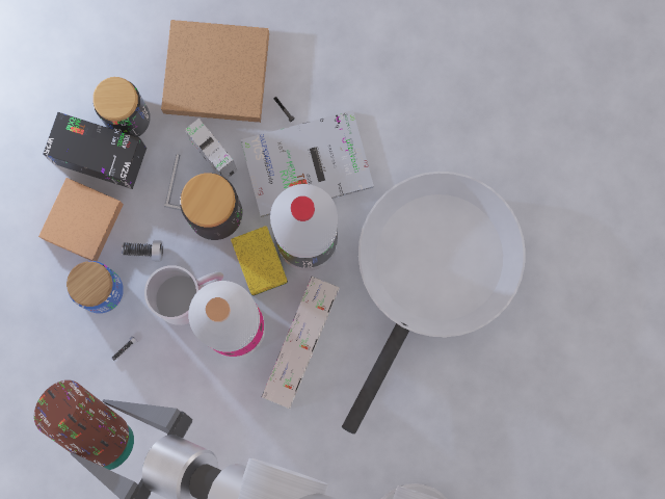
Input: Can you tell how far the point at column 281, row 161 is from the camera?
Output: 6.8 ft.
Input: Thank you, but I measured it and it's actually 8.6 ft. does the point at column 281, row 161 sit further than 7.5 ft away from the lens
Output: Yes.
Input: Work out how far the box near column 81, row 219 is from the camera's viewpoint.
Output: 8.5 ft.
